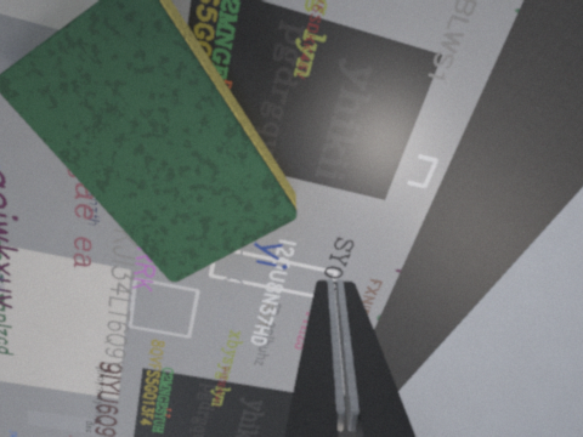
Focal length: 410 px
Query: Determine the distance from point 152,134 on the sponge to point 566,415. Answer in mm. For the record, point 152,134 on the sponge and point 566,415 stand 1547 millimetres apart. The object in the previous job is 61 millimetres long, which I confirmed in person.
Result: 1547 millimetres
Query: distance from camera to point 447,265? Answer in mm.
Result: approx. 208 millimetres
